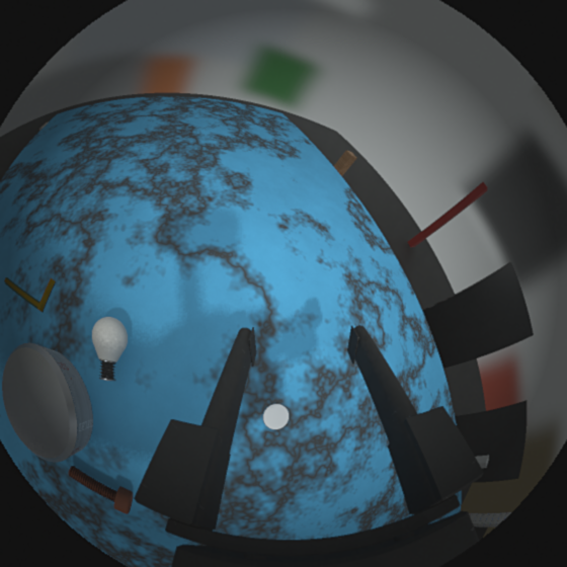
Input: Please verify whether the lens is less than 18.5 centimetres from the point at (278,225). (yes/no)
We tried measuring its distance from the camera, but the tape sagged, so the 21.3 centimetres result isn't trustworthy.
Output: No
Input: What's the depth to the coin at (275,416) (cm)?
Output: Around 14.1 centimetres
